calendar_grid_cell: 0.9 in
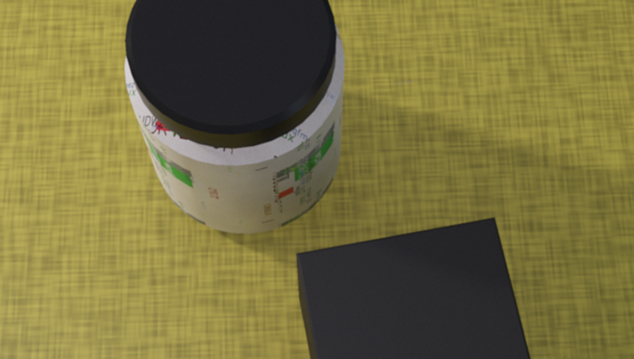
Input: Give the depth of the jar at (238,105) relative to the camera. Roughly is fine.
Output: around 14 in
